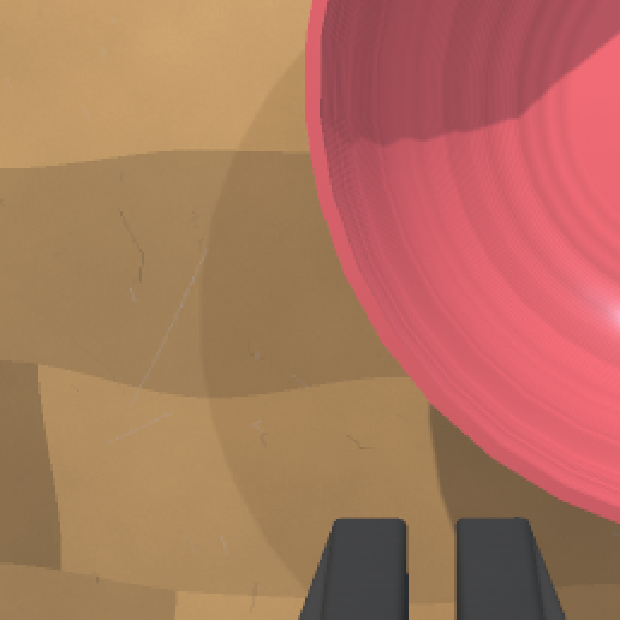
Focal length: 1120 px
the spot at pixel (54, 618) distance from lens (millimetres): 298
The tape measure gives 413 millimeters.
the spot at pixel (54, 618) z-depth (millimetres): 413
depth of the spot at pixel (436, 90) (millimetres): 341
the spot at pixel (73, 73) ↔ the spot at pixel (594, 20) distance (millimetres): 176
